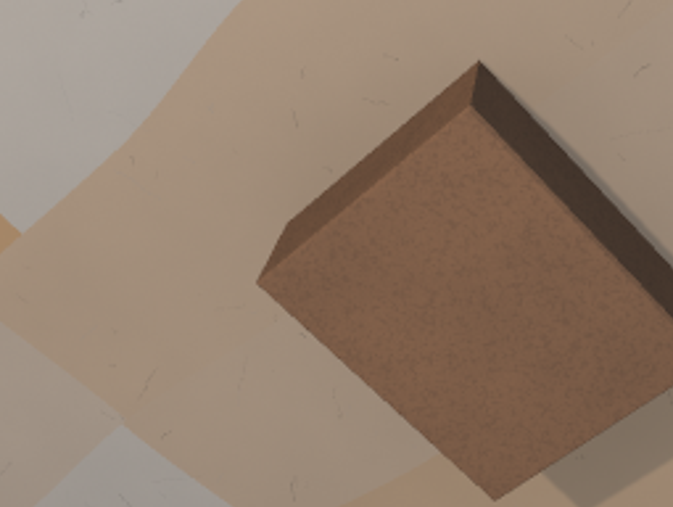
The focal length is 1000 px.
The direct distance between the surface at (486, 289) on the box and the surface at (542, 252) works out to 0.014 m.
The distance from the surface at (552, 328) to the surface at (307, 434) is 0.087 m.
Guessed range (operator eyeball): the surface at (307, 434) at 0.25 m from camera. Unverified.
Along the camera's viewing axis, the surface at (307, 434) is 0.269 m out.
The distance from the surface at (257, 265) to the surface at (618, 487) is 0.109 m.
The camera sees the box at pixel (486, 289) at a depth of 0.204 m.
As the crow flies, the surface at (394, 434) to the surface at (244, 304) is 0.052 m.
